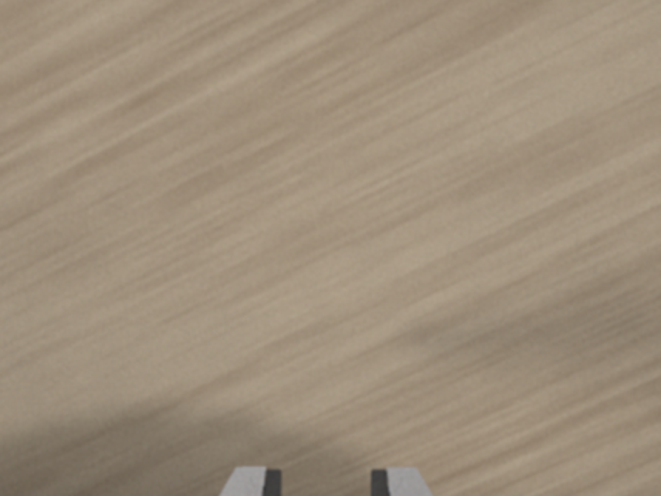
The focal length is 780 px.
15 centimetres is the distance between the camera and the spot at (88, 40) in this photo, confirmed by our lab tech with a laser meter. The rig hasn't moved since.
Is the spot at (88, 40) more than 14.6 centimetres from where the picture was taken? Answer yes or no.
yes
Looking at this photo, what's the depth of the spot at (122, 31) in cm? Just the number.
14.9
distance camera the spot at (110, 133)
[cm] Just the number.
15.6
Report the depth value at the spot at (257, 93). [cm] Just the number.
15.3
